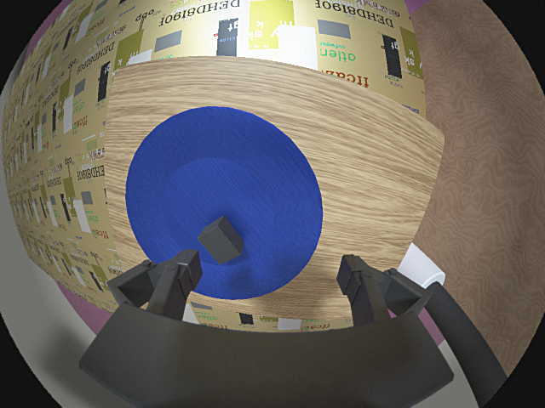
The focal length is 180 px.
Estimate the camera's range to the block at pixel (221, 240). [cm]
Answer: The depth is 17 cm.
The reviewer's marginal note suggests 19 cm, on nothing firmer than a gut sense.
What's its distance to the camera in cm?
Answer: 17 cm or so.
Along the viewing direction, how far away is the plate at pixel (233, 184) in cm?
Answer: Its depth is about 18 cm.
